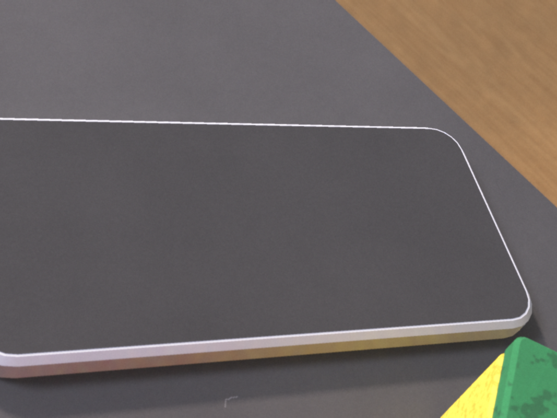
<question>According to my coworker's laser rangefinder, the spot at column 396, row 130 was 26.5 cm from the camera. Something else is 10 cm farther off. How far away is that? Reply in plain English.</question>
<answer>That comes to 36.5 cm.</answer>
